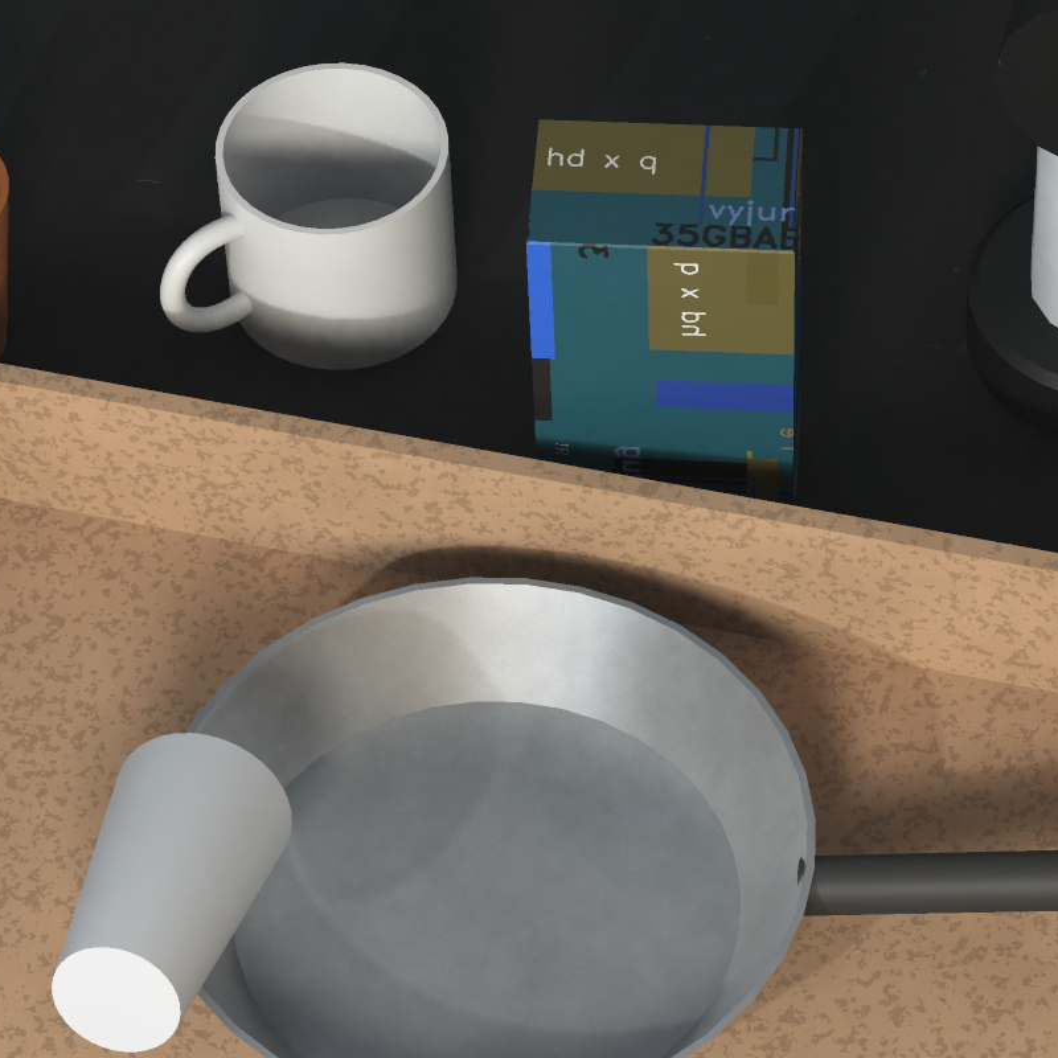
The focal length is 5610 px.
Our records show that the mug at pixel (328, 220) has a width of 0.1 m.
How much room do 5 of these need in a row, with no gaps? 0.5 m.
